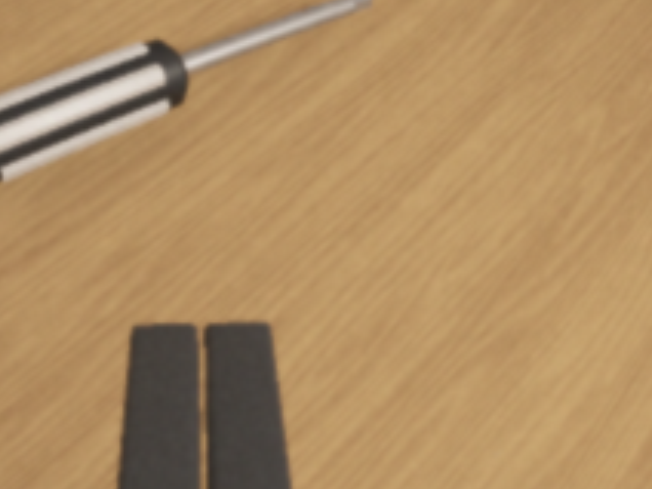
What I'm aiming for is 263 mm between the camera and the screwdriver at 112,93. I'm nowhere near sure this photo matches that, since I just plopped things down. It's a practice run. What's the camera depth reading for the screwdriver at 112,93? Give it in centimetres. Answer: About 22.6 cm.
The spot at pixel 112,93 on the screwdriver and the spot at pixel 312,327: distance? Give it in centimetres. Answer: It comes to 9.4 cm.
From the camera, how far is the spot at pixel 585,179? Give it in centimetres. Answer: Close to 32.4 cm.
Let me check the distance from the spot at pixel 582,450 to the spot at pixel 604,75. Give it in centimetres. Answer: It comes to 16.9 cm.
